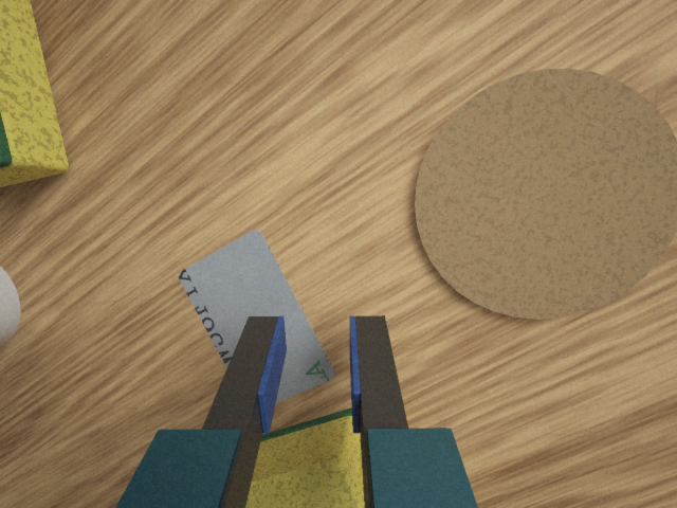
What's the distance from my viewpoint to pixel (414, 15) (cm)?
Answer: about 15.1 centimeters
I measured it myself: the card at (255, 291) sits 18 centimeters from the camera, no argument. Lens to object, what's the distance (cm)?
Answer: 18 centimeters
